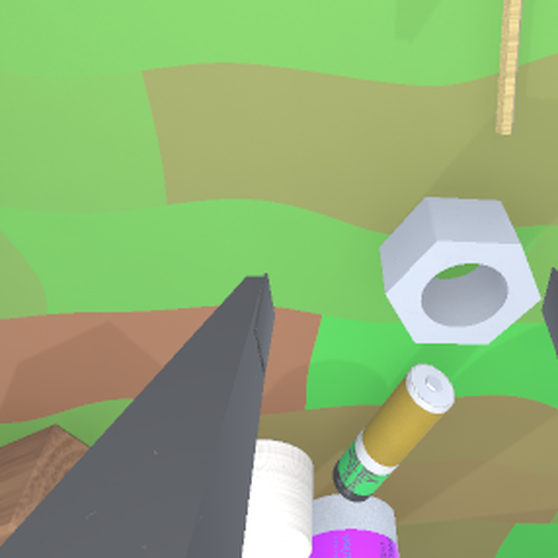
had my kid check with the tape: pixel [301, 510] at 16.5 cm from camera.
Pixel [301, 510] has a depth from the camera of 16.5 cm.
